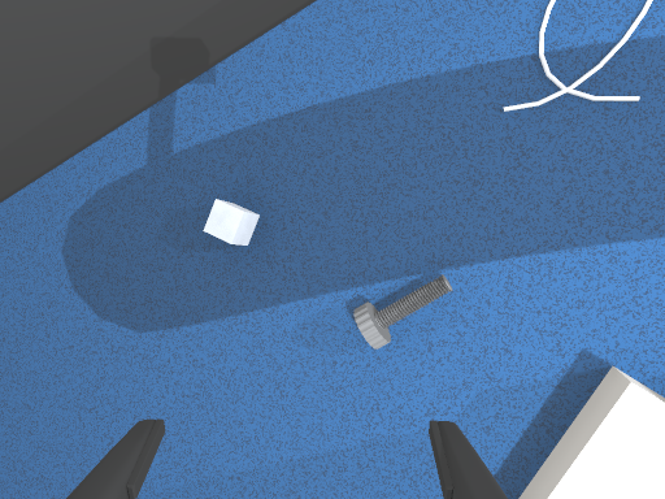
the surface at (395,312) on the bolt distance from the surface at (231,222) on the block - 16.7 centimeters
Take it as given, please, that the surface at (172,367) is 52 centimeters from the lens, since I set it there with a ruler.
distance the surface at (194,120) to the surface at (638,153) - 39.7 centimeters
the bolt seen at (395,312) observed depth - 42.8 centimeters
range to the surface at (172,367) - 52 centimeters
